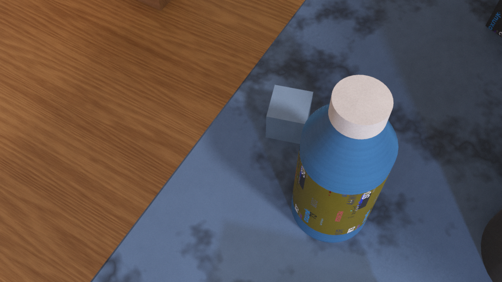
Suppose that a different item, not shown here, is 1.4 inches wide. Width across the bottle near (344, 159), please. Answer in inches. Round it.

2 inches

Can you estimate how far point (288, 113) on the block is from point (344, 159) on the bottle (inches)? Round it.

4 inches

